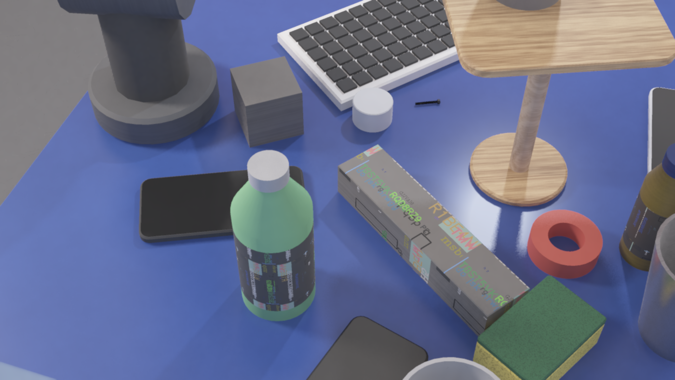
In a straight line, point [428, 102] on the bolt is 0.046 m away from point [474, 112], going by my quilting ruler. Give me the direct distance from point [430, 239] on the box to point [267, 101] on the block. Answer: about 0.203 m
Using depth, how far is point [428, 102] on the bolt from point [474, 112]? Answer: 0.046 m
